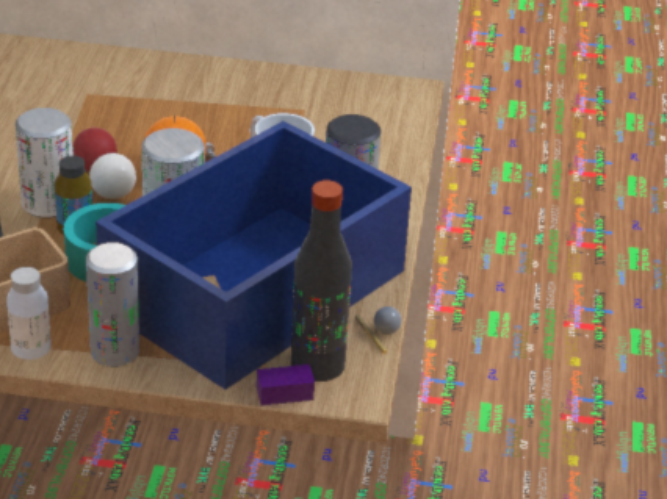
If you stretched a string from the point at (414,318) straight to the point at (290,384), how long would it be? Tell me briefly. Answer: I get 2.8 feet.
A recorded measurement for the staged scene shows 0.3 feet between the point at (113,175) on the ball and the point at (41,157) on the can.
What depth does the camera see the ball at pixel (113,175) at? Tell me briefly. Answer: 6 feet.
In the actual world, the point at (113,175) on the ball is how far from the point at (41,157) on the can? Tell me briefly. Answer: Straight line: 0.3 feet.
